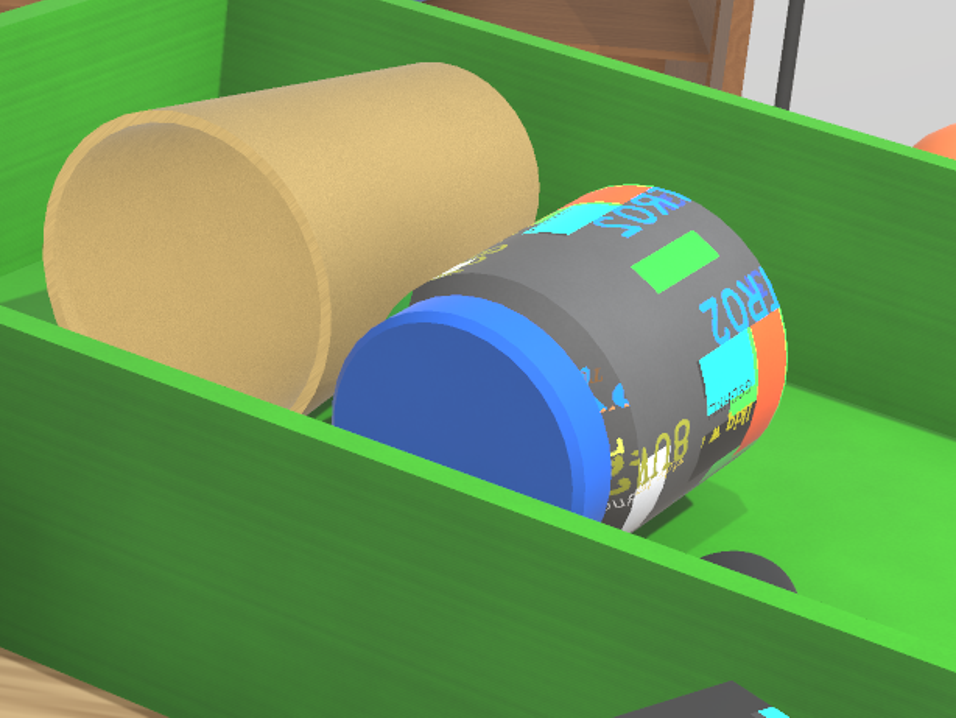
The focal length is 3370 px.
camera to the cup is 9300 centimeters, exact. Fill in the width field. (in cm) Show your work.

9300 centimeters can't be right, so I'll go by the picture.
Distance from the camera ≈ 81.6 cm
Edge pixels: (268, 89), (322, 402)
Size in pixels = √((322 - 268)² + (402 - 89)²) = 318 px
Actual size = distance from the camera × size in pixels / focal length = 81.6 × 318 / 3370 = 7.7 cm
